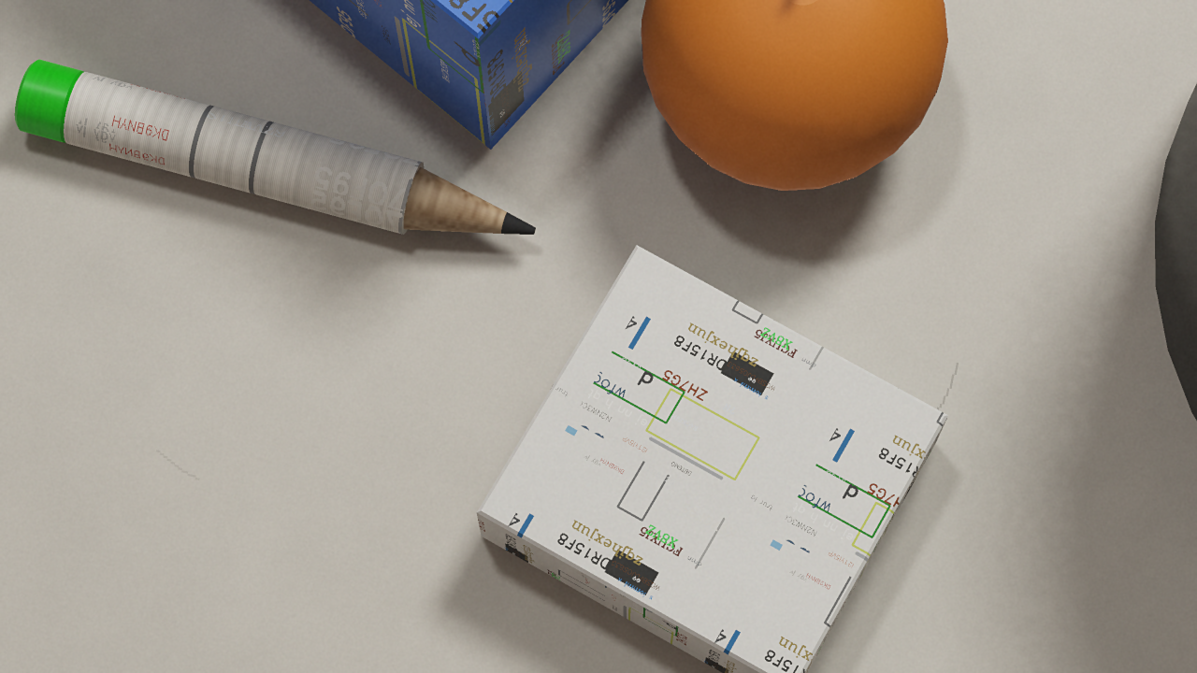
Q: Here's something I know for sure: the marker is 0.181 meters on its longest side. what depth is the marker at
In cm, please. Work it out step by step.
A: Physical size = 18.1 cm (as stated)
Edges: (18, 92), (534, 230)
Size in the image = √((534 − 18)² + (230 − 92)²) = 534 px
Focal length ≈ 2980 px
Distance = focal length × physical size ÷ size in the image = 2980 × 18.1 ÷ 534 = 101.0 cm
